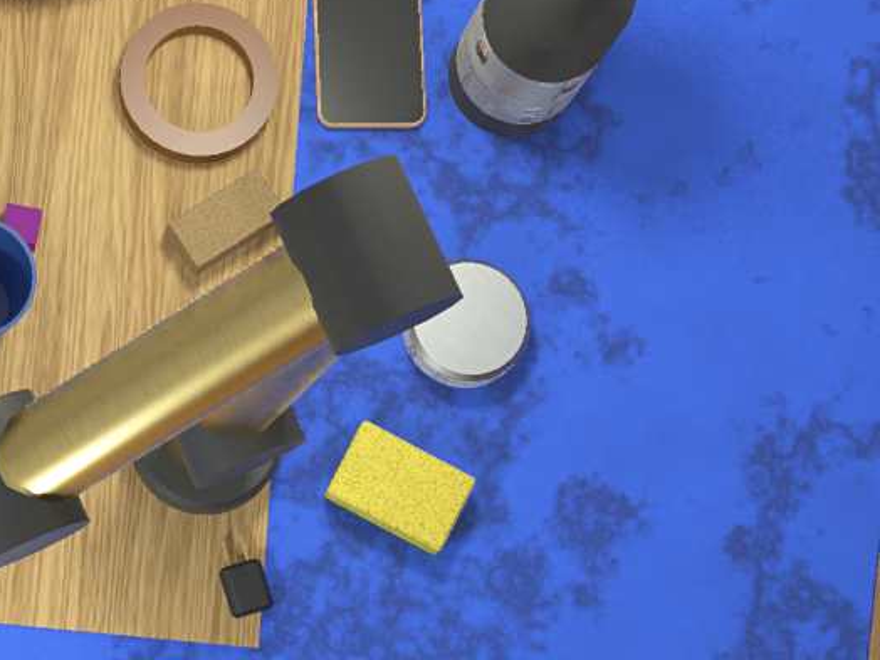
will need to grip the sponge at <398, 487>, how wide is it Something like 0.06 m.
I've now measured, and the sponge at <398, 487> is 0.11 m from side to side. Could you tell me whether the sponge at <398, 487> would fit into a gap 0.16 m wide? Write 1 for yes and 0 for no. 1
